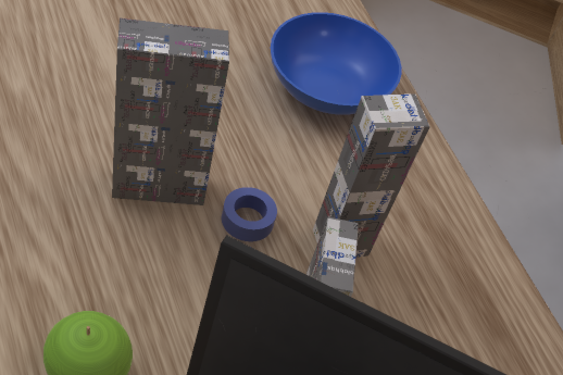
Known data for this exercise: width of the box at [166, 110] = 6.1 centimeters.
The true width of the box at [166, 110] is 6.1 centimeters.
